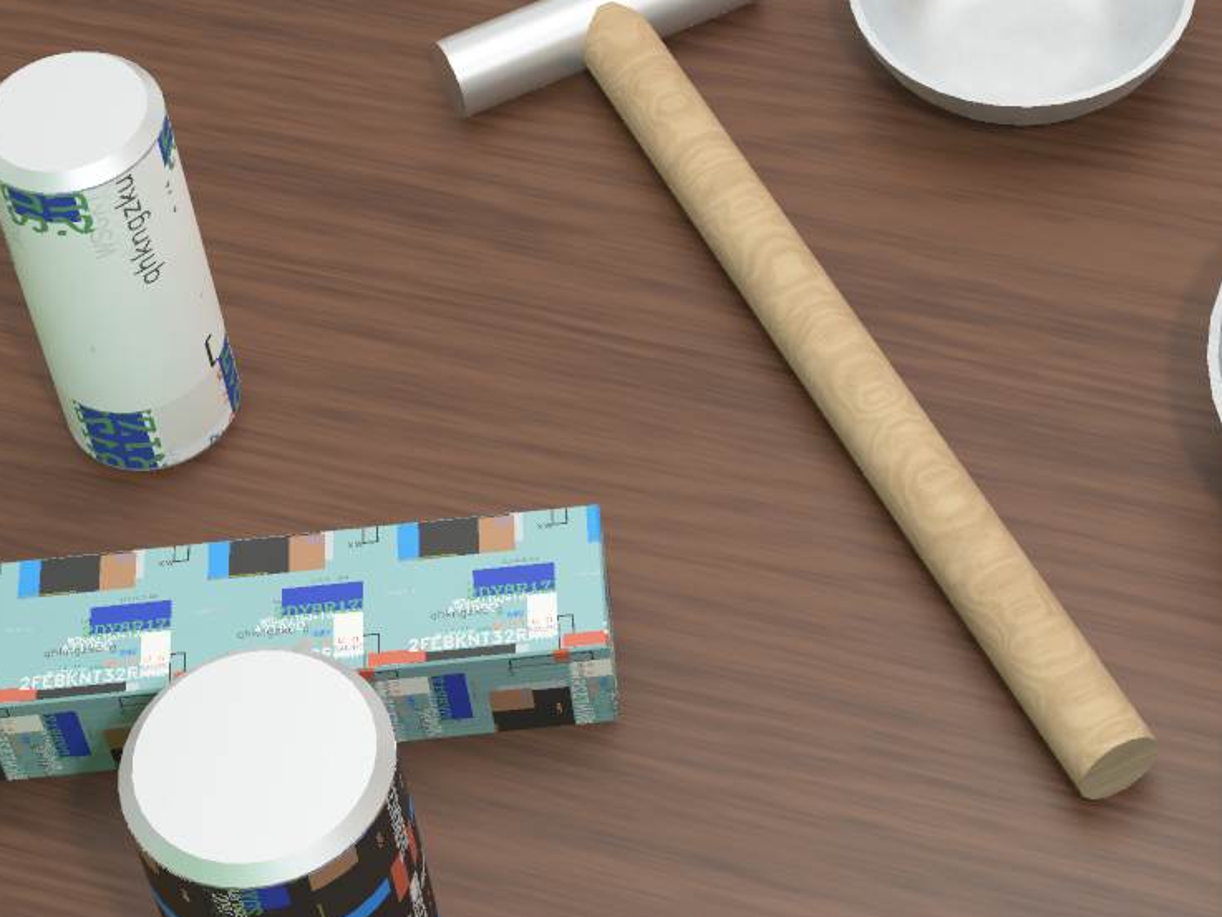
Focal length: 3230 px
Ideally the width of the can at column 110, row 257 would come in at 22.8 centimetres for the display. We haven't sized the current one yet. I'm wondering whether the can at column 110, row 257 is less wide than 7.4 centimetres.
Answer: Yep.
